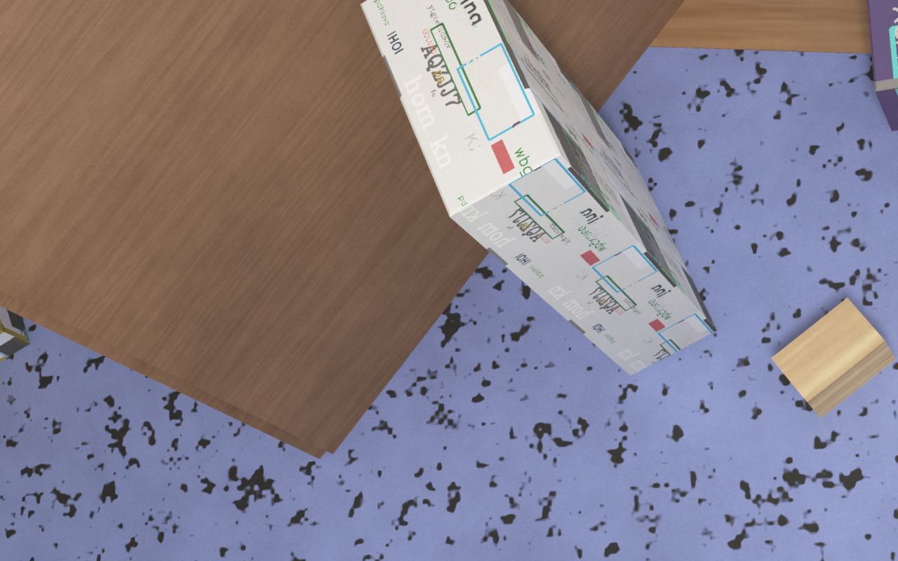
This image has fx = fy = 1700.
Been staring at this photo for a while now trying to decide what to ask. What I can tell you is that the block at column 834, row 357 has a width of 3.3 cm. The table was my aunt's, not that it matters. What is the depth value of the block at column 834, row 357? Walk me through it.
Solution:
Physical span = 3.3 cm (your figure)
Edges: (796, 388), (872, 327)
Span in the image = sqrt((872 - 796)**2 + (388 - 327)**2) = 97 px
Distance from the camera = focal length * physical span / span in the image = 1700 * 3.3 / 97 = 57.8 cm
